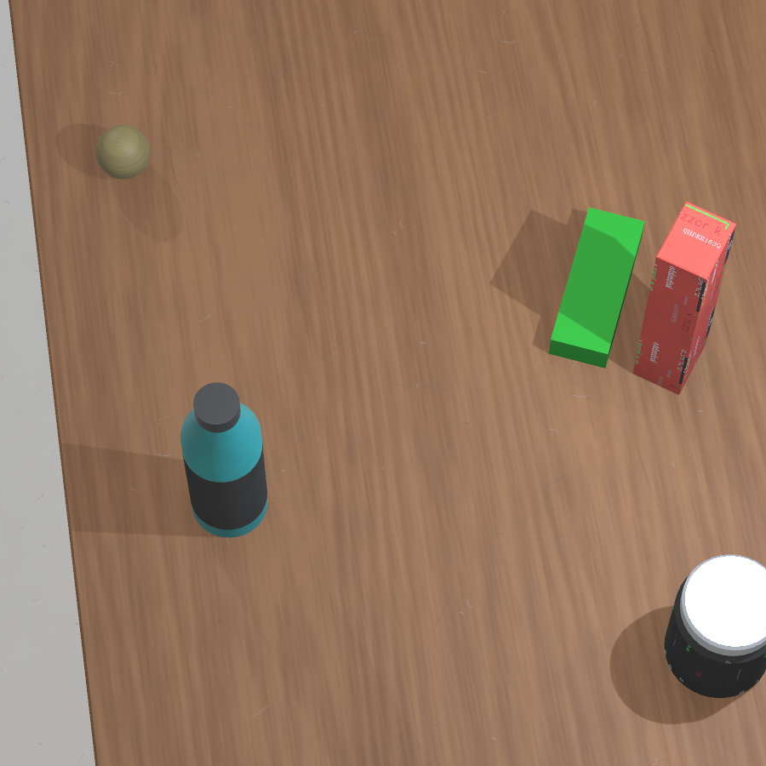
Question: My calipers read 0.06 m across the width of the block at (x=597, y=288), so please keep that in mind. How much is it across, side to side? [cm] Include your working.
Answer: Actual size ≈ 6.0 cm (as stated)
Answer: 6.0 cm
